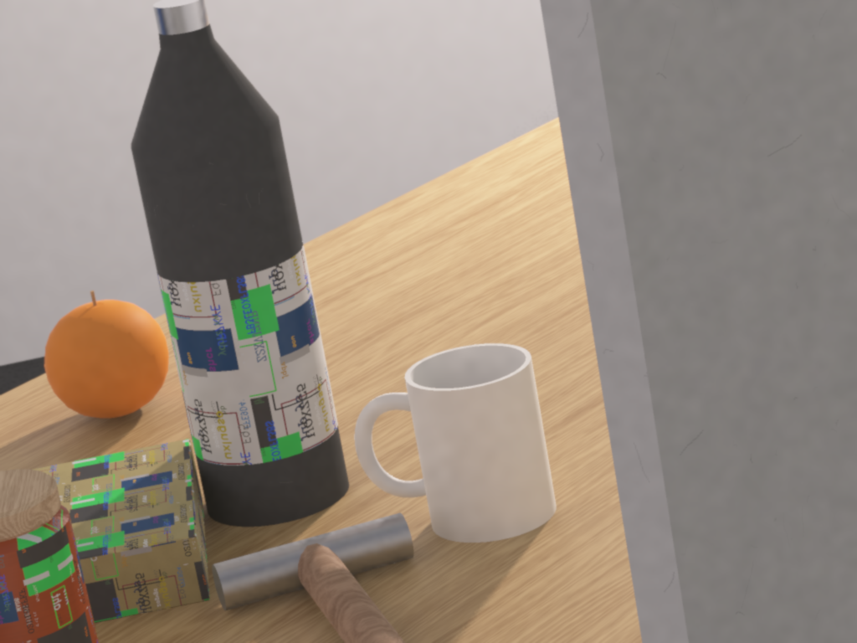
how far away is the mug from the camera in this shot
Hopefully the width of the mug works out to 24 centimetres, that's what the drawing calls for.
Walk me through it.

Physical span ≈ 10.9 cm
Opposite edges: (359, 463), (543, 432)
Apparent span = √((543 - 359)² + (463 - 432)²) = 187 px
Focal length ≈ 2800 px
Depth = focal length · physical span / apparent span = 2800 · 10.9 / 187 = 163.2 cm
